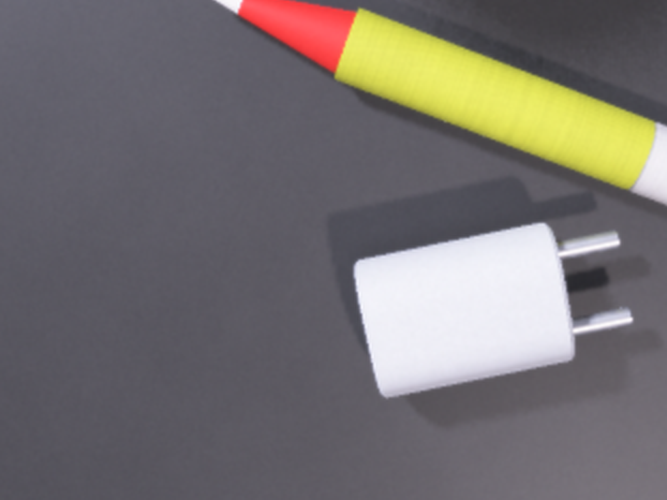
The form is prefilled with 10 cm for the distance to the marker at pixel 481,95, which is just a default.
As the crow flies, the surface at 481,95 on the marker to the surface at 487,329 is 5.3 cm.
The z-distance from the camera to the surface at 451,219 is 29.1 cm.
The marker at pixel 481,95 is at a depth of 26.8 cm.
